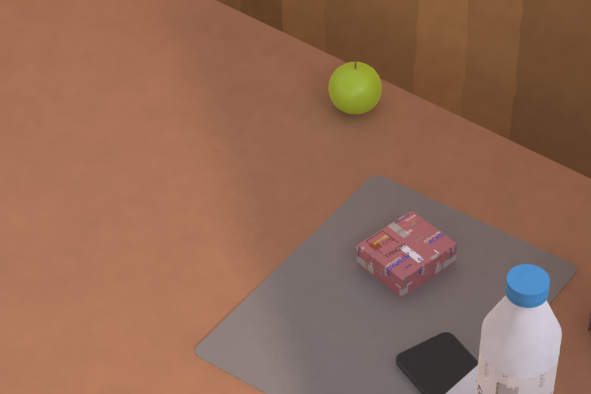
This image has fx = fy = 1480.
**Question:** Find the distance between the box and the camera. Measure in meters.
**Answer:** 1.597 m

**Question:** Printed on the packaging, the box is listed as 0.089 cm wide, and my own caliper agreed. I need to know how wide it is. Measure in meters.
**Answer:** That 0.089 cm doesn't fit this picture. I'd estimate 0.089 m.

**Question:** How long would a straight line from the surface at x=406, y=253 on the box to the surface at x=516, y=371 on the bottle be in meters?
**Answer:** 0.558 m

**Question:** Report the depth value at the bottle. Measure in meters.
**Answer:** 1.049 m

